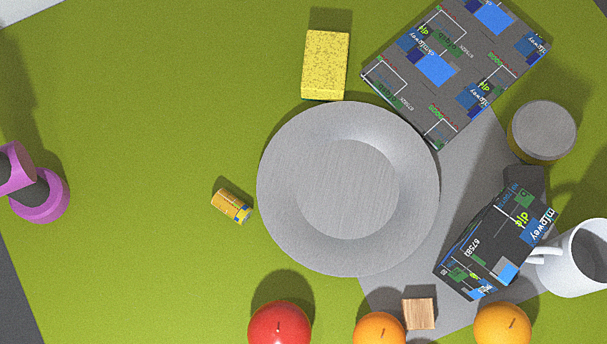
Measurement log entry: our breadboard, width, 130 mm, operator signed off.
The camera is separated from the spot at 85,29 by 940 mm.
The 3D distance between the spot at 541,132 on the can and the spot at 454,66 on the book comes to 148 mm.
